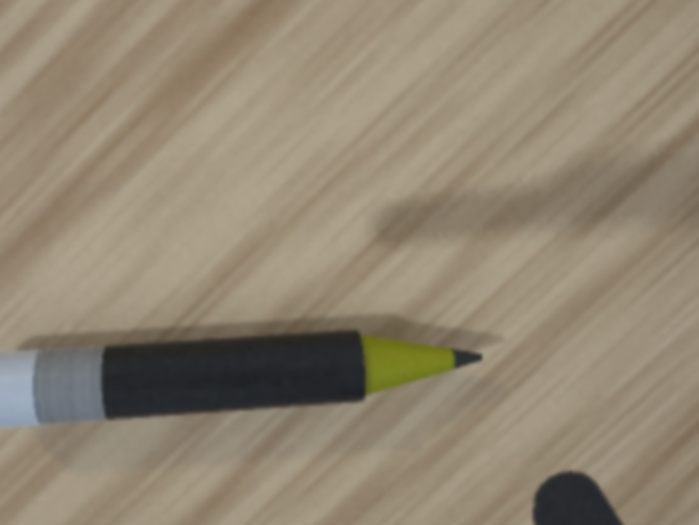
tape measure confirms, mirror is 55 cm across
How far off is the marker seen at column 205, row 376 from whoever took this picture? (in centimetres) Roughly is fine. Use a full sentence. The range from the camera to the marker seen at column 205, row 376 is 20 cm.
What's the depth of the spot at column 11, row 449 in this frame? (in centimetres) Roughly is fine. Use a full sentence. Measured from the camera, the spot at column 11, row 449 is 21 cm away.
